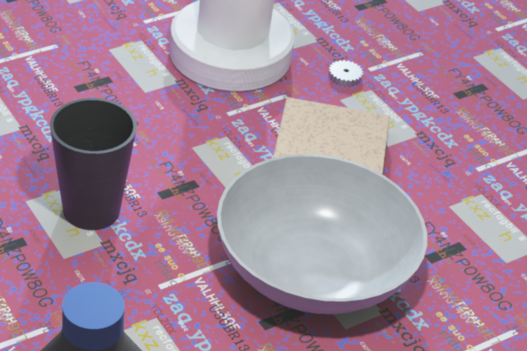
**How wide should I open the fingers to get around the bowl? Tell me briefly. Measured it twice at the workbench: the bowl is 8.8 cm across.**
From what you told me, 8.8 cm.

